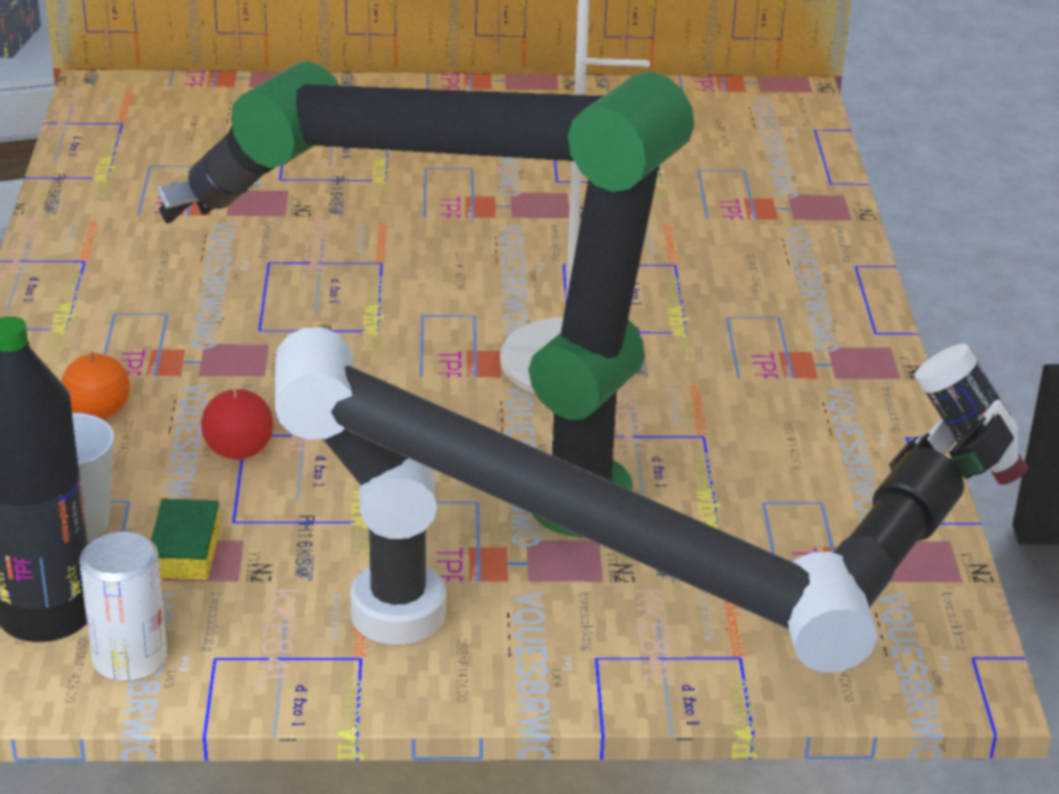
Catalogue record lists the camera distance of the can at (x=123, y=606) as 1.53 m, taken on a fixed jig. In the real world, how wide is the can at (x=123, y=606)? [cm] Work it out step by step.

Distance from the camera ~ 153.0 cm (your figure)
Endpoints: (86, 611), (162, 601)
Apparent span = sqrt((162 - 86)**2 + (611 - 601)**2) = 77 px
Focal length ~ 2130 px
Actual span = distance from the camera * apparent span / focal length = 153.0 * 77 / 2130 = 5.5 cm
